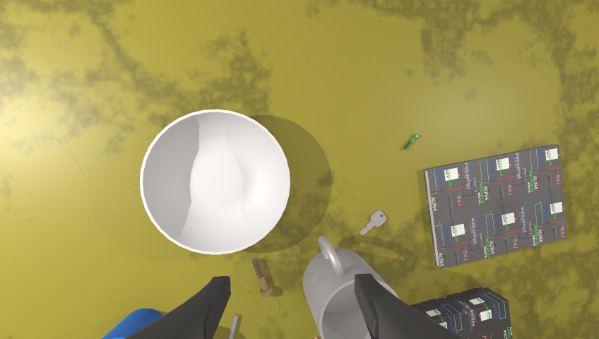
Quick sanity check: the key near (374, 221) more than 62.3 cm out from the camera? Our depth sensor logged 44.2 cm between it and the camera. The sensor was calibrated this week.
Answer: no
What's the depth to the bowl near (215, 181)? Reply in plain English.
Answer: The bowl near (215, 181) sits 40.4 cm from the camera.
